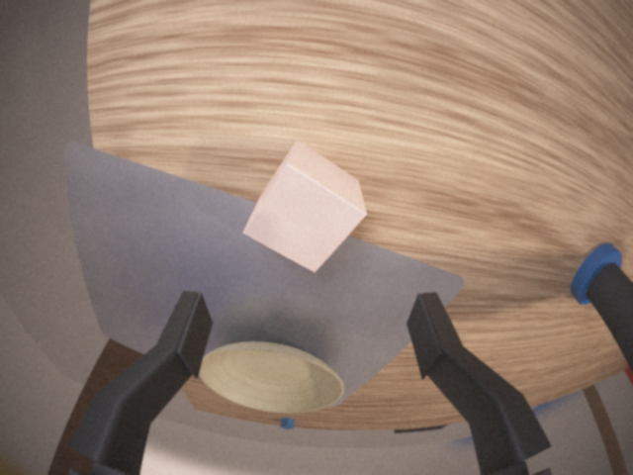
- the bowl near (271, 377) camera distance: 340 mm
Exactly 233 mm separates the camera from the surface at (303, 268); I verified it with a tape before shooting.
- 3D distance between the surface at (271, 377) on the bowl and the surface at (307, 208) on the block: 289 mm
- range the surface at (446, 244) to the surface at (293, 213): 141 mm
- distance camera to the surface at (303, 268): 233 mm
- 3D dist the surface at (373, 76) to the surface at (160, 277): 260 mm
